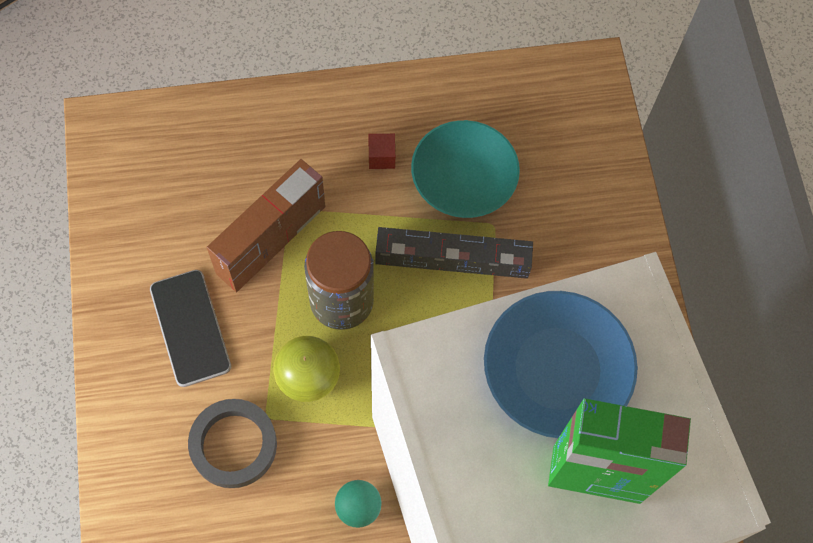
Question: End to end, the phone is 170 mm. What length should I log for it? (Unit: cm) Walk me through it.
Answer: Real size ≈ 17.0 cm (as stated)
No estimate is needed, so the answer is 17.0 cm.
